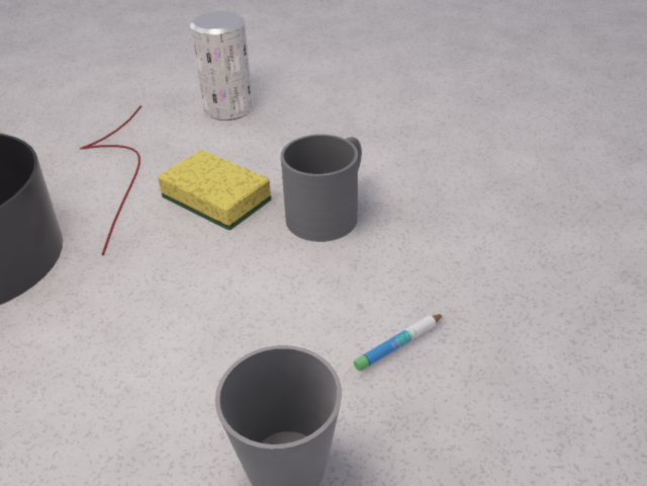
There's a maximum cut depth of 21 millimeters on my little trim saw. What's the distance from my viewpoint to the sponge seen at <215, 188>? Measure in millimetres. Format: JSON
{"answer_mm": 702}

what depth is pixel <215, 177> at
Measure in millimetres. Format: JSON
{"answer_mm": 718}

